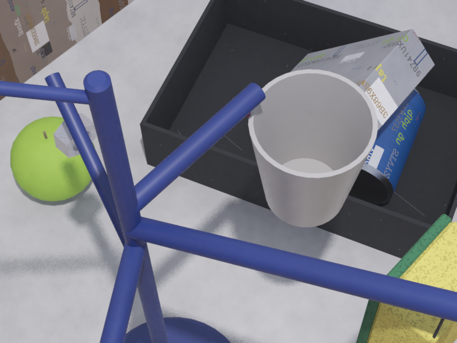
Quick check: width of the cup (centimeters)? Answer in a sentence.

I'd put it at 7 centimetres.

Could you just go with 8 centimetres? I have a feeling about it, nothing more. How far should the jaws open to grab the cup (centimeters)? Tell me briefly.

Somewhere near 7 centimetres.

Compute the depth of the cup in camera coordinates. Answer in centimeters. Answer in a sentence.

It's 63 centimetres away.

